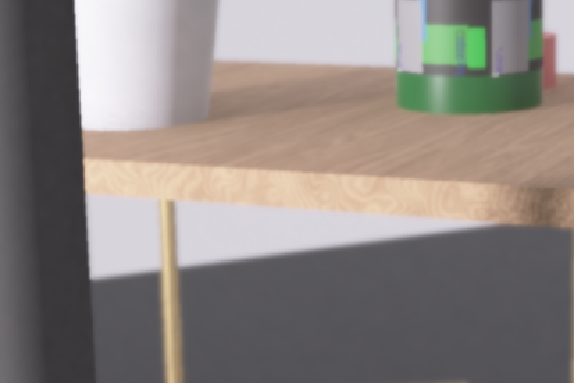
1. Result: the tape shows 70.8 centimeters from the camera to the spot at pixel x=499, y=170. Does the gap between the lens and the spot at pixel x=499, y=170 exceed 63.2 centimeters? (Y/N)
Y
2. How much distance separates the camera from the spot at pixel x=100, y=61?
about 82.2 centimeters
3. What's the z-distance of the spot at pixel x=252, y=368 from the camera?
about 522.6 centimeters
